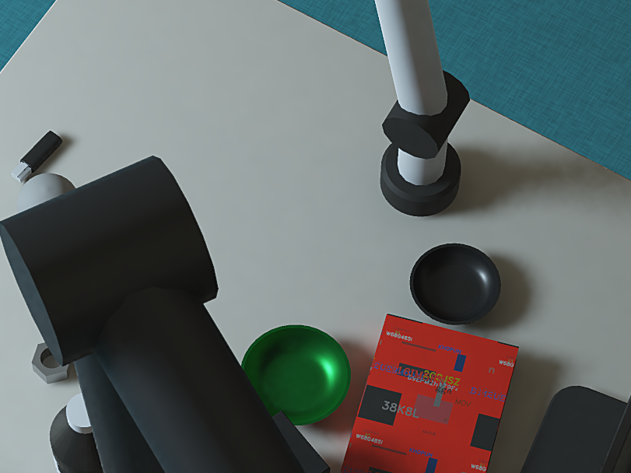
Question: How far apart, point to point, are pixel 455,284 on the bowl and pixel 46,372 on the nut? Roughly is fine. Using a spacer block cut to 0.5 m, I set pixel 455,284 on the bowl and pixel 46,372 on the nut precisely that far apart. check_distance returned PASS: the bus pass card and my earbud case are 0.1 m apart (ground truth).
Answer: 0.5 m

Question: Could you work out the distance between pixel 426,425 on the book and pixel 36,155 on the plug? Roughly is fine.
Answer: 0.6 m

